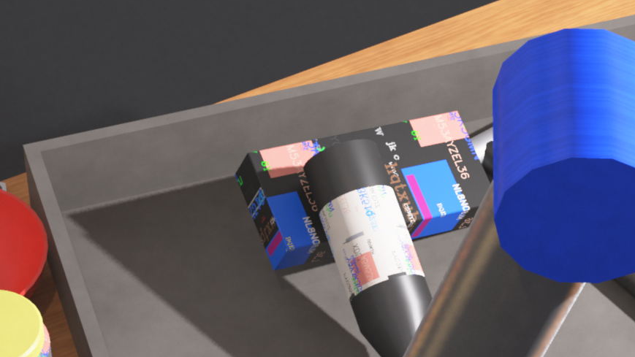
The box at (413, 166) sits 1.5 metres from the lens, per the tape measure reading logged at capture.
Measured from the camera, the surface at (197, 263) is 1.51 metres away.
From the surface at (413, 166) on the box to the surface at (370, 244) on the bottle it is 0.12 metres.
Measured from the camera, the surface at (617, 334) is 1.46 metres away.
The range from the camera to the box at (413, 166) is 1.5 metres.
